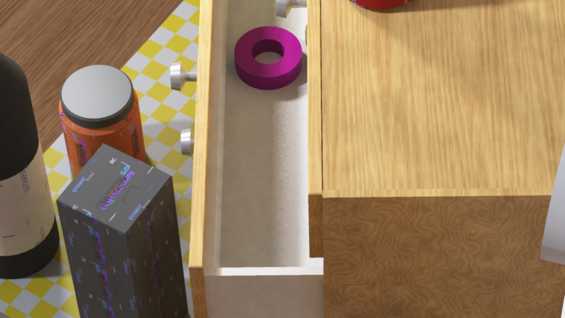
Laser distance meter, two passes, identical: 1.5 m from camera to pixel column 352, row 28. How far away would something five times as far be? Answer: 7.5 m
